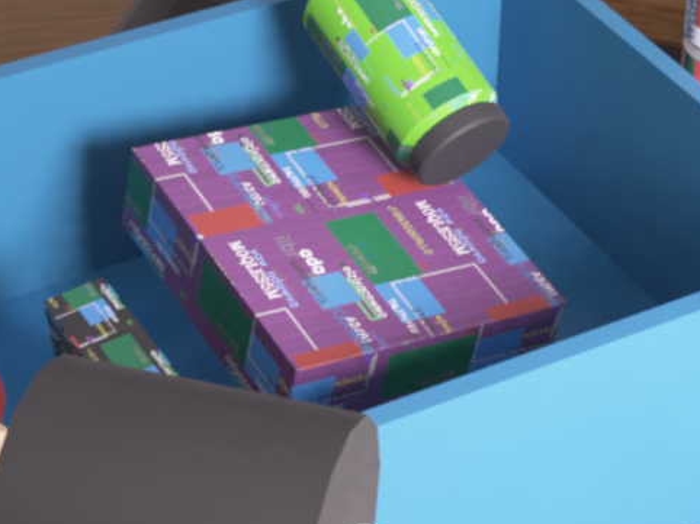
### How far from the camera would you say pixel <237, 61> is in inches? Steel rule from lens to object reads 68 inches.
Relative to the camera, pixel <237, 61> sits at a depth of 68 inches.

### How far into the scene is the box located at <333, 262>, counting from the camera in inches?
Measured from the camera, the box located at <333, 262> is 61.7 inches away.

